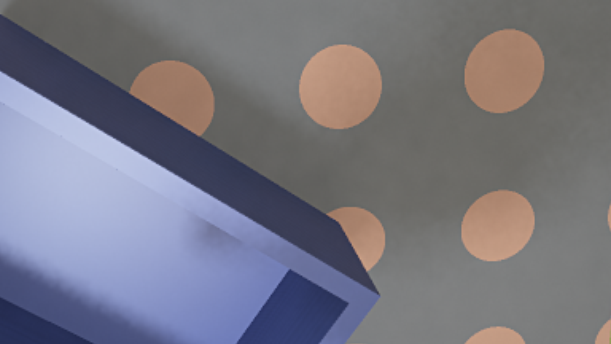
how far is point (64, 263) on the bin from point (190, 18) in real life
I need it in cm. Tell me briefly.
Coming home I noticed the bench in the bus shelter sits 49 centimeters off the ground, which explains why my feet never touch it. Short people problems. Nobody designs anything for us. It comes to 9.7 cm.
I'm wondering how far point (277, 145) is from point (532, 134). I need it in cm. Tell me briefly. Straight line: 9.4 cm.
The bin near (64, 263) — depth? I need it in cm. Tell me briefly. Close to 20.6 cm.
